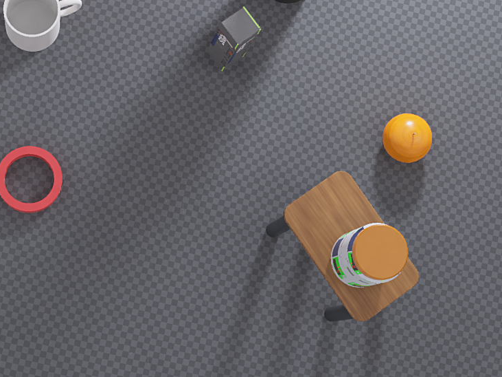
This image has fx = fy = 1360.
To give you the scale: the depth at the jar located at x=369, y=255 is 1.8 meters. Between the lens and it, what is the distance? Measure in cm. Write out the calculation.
Depth = 180.0 cm (given)
So the depth is 180.0 cm.
